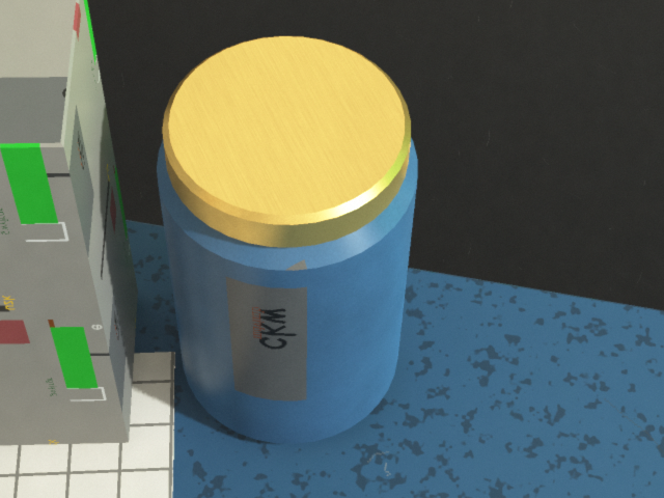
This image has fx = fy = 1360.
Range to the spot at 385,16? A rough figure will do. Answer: 77cm.
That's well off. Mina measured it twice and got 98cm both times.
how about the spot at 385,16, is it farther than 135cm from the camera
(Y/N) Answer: N.
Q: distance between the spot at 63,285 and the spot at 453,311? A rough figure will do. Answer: 22cm.
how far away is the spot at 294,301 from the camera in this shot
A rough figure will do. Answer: 52cm.
